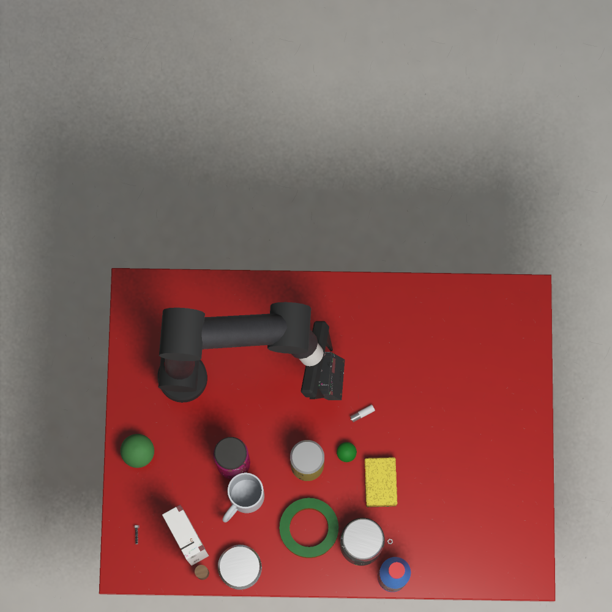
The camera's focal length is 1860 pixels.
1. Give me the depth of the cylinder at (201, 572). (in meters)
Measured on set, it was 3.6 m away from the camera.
That's 3.6 m.
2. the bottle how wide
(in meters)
0.06 m wide.
